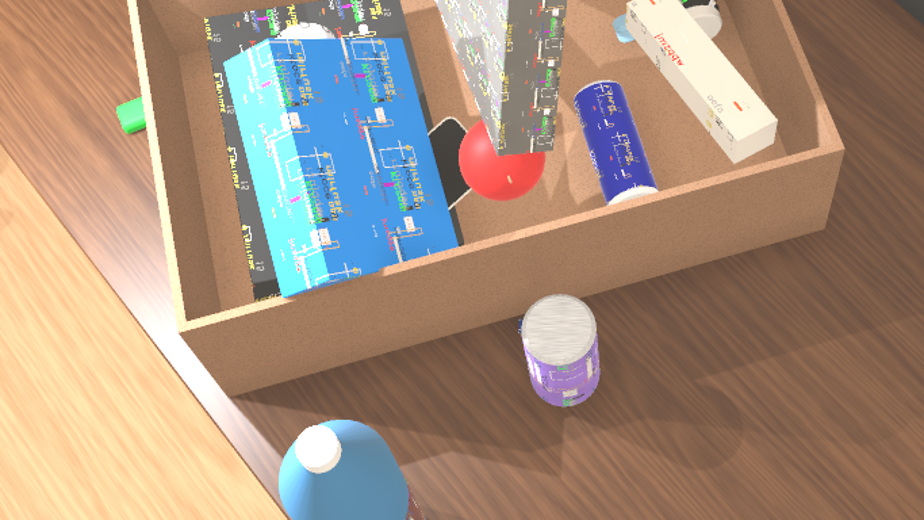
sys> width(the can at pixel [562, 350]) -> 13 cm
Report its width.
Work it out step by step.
Physical span = 13.0 cm (given)
Answer: 13.0 cm
